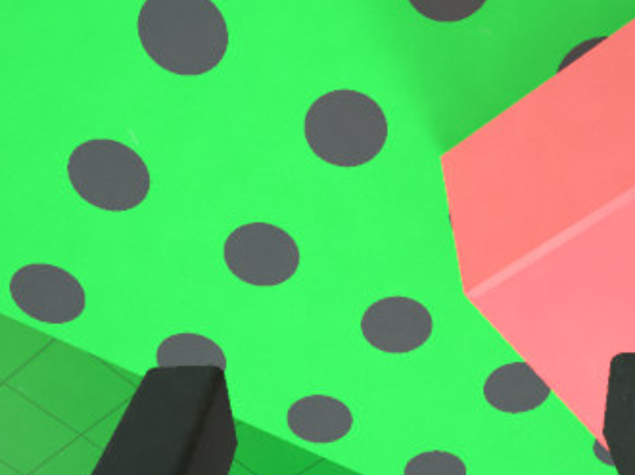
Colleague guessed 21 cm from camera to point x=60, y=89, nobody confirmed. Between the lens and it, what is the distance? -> roughly 18 cm
